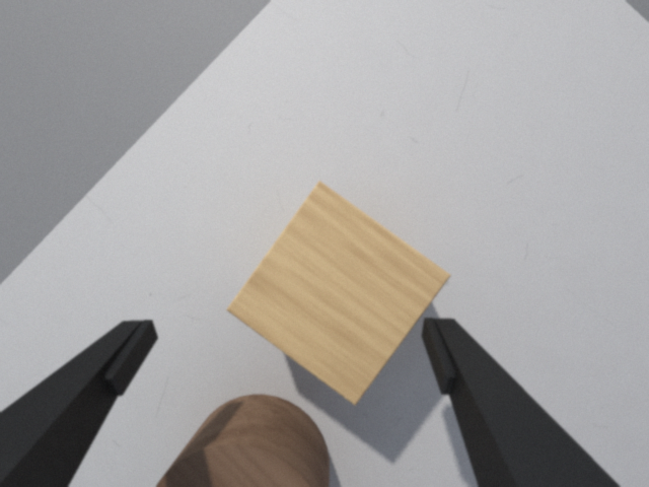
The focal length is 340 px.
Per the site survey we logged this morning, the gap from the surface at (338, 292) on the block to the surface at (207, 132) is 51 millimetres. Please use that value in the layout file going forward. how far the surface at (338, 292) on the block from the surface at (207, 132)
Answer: 51 millimetres.
